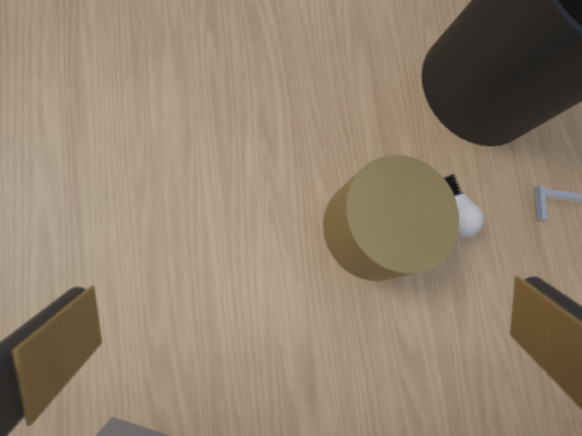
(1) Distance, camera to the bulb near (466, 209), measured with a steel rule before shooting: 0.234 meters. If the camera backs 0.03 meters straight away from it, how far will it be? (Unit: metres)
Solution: Going by the figure you gave, it's 0.264 meters.
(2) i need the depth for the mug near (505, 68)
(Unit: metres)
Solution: 0.211 meters.
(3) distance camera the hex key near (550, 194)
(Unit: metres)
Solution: Depth: 0.264 meters.
